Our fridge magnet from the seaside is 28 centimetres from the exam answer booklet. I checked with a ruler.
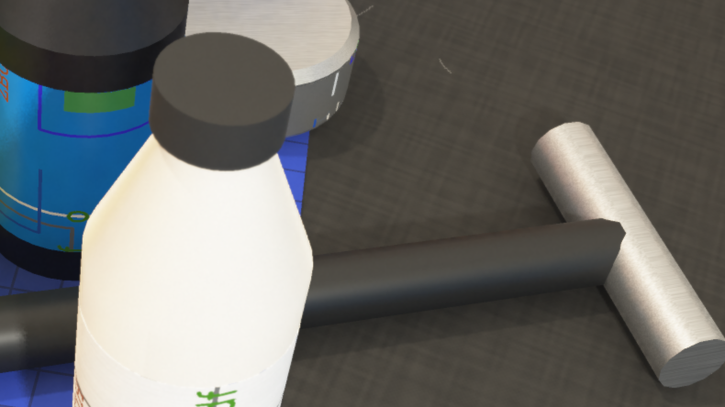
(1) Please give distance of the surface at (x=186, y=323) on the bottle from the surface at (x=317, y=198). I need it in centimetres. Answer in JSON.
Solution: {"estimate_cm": 22.5}
